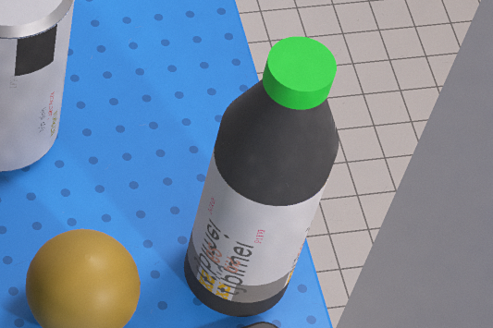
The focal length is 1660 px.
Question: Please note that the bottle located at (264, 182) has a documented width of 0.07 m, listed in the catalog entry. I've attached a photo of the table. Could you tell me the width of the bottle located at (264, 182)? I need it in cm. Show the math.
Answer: Real size = 7.0 cm (given)
Answer: 7.0 cm
